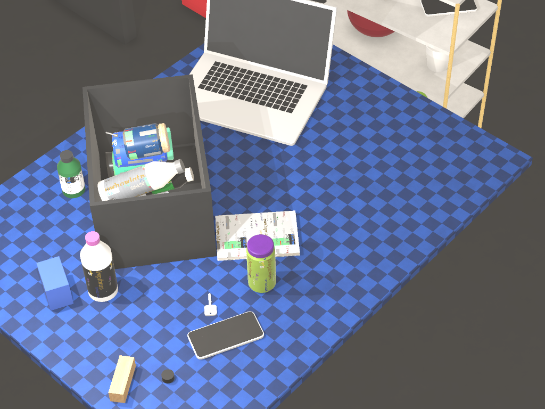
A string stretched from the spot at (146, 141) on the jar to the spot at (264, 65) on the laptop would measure 0.55 m.
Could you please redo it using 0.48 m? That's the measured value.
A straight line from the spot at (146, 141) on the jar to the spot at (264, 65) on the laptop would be 0.48 m long.
